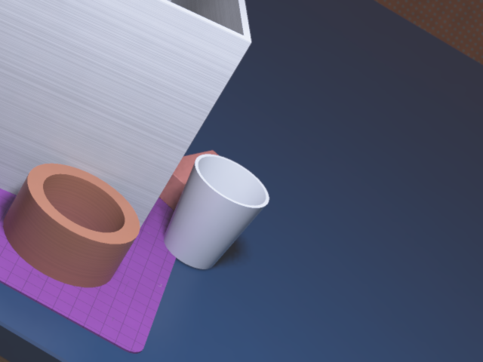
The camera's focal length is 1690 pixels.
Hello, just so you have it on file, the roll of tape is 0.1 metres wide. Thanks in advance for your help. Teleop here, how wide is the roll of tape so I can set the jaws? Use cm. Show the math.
Real size = 10.0 cm (from the question)
Answer: 10.0 cm
